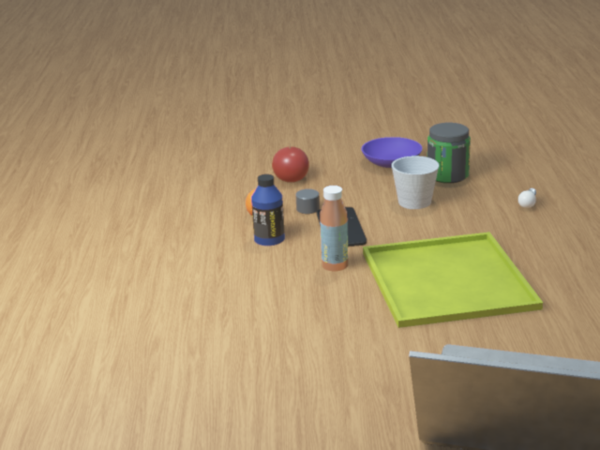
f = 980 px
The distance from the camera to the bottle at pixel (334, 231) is 167 cm.
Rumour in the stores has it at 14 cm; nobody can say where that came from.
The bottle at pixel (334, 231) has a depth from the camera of 167 cm.
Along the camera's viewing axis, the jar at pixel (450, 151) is 197 cm out.
